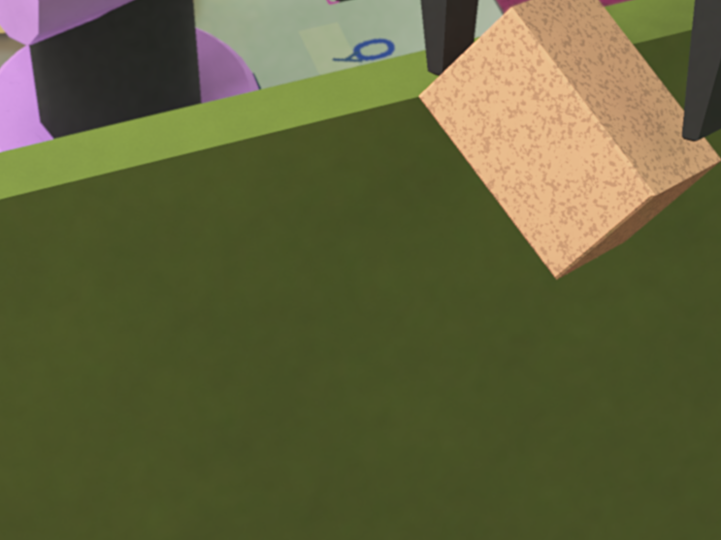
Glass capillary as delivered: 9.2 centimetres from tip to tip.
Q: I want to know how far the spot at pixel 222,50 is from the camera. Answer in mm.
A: It's 1122 millimeters away.
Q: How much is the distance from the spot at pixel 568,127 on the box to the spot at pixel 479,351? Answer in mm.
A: About 222 millimeters, straight-line.
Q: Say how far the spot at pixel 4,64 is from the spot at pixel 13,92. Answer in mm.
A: 22 millimeters
